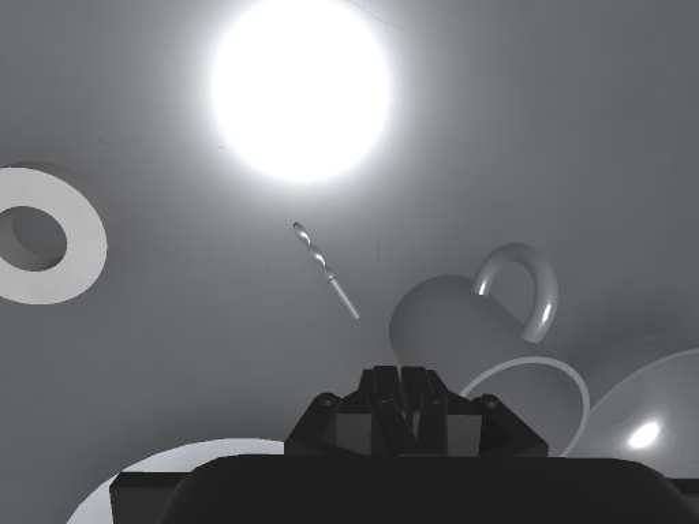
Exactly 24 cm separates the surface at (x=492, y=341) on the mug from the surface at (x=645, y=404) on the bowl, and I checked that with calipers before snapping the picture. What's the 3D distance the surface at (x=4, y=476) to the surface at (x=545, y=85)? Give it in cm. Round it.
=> 43
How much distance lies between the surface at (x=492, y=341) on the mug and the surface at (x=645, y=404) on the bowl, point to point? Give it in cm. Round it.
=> 24
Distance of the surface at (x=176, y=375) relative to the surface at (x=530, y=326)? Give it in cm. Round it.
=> 22
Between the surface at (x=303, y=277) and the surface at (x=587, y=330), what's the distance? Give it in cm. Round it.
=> 22
